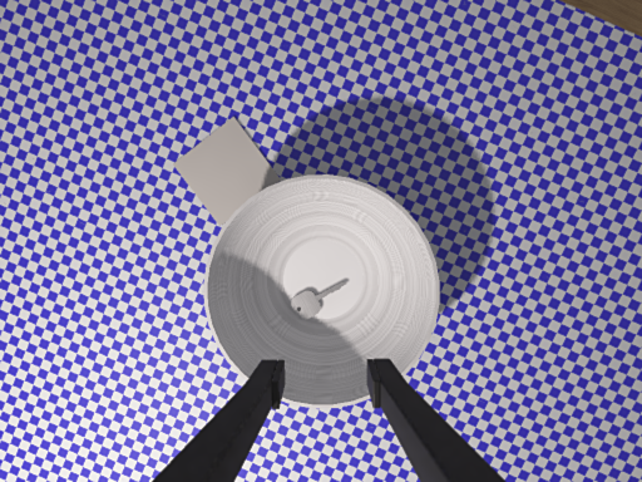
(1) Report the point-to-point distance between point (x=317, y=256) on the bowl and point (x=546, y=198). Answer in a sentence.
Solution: Going straight from point (x=317, y=256) on the bowl to point (x=546, y=198) covers 8.7 inches.
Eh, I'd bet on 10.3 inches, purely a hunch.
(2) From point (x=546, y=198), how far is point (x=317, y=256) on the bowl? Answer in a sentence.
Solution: A string stretched from point (x=317, y=256) on the bowl to point (x=546, y=198) would measure 8.7 inches.
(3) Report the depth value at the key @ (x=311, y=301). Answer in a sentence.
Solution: The camera sees the key @ (x=311, y=301) at a depth of 15.6 inches.
